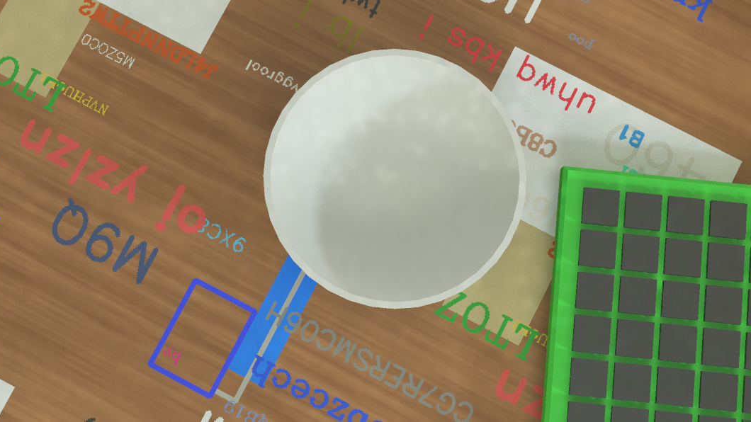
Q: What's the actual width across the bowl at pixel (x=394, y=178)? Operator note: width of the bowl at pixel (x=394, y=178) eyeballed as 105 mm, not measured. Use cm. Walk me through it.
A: Depth ~ 72.7 cm
Endpoints: (302, 86), (487, 271)
Span in pixels = sqrt((487 - 302)**2 + (271 - 86)**2) = 262 px
Focal length ~ 1650 px
Actual span = depth * span in pixels / focal length = 72.7 * 262 / 1650 = 11.5 cm
